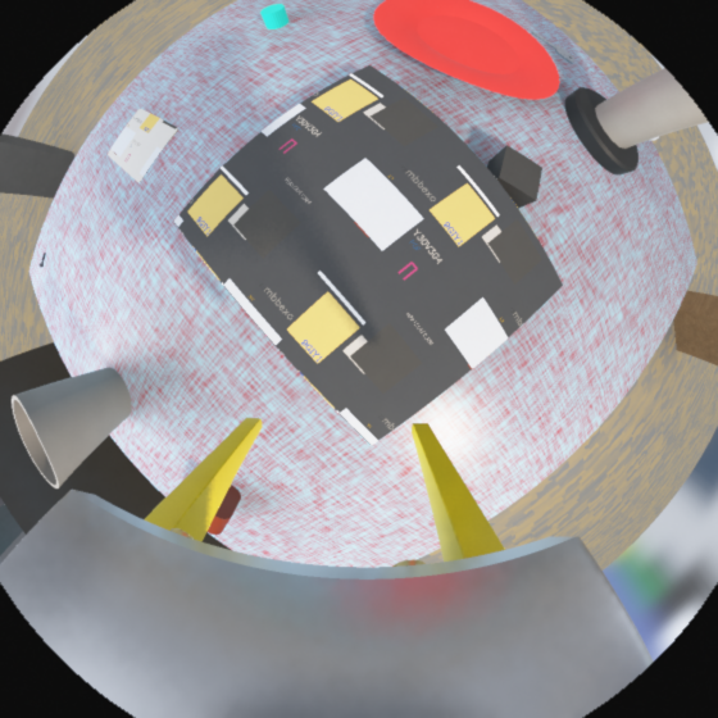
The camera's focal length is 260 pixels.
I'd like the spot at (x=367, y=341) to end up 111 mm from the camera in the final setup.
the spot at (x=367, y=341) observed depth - 131 mm
